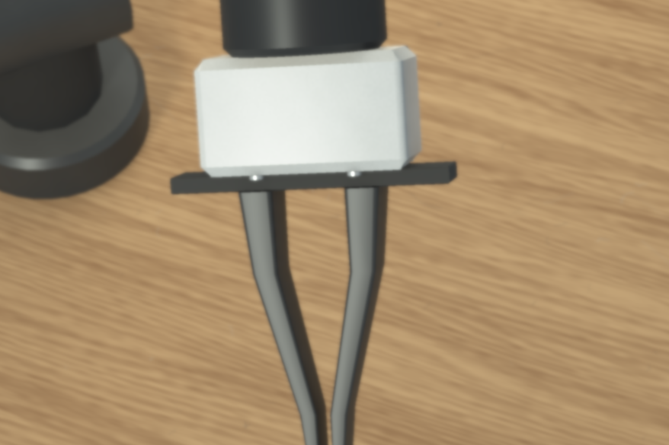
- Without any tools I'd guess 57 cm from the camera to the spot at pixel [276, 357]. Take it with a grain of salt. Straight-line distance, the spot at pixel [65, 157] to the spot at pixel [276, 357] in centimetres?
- 15.9 cm
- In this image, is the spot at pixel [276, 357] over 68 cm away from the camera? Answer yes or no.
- yes
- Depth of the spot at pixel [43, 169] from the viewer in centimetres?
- 114.2 cm
